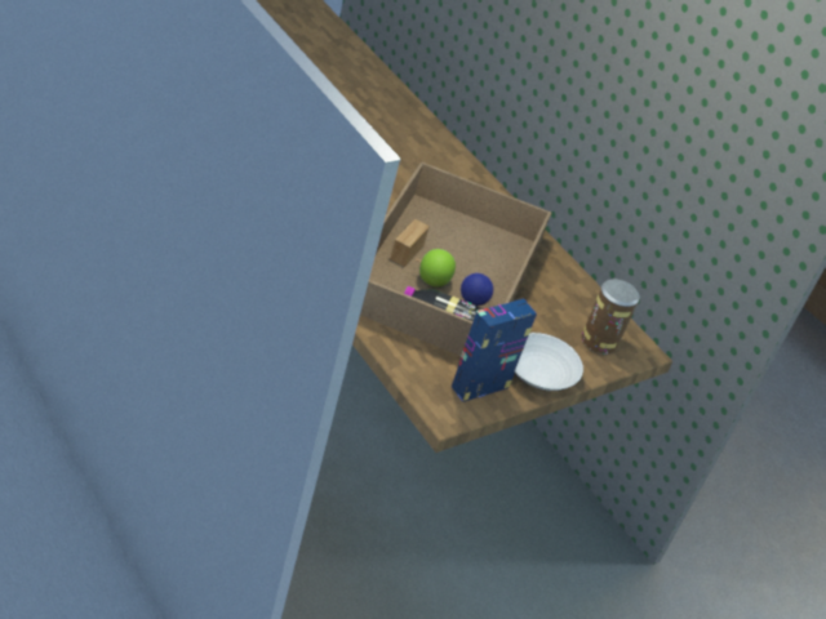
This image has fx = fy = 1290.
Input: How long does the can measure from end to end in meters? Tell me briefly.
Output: 0.13 m or so.
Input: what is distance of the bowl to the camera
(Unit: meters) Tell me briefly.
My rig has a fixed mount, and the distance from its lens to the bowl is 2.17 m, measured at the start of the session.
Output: It's 2.17 m away.
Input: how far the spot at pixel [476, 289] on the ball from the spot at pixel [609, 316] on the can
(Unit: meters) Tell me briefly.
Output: 0.23 m
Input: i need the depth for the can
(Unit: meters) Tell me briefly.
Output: Depth: 2.16 m.
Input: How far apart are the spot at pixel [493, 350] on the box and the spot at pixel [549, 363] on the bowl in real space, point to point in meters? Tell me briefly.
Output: It comes to 0.2 m.
